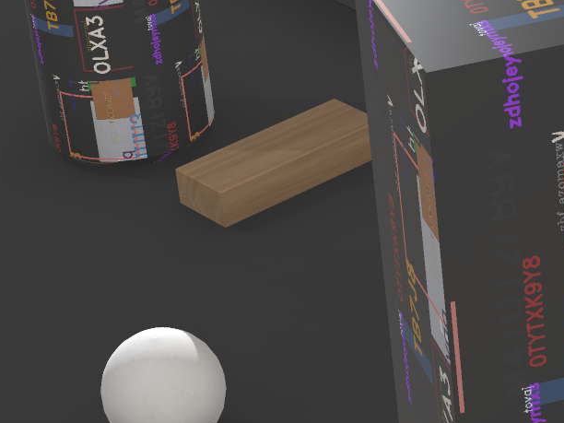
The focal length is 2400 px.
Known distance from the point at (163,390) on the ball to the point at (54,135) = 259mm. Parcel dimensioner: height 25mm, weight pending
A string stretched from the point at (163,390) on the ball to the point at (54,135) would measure 259mm.
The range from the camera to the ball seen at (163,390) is 833mm.
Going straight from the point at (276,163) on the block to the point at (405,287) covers 305mm.
